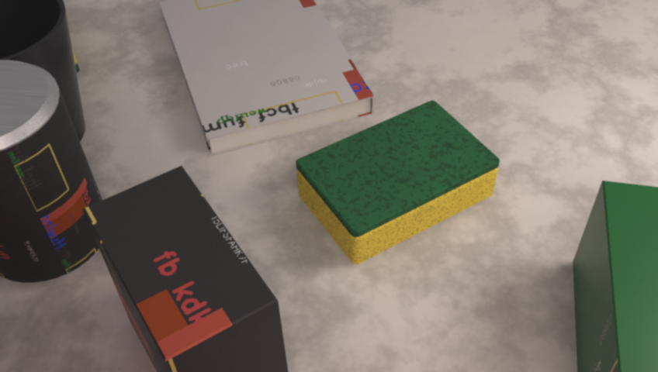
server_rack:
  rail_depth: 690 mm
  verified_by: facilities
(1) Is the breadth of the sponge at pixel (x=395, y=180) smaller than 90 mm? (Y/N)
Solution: Y.
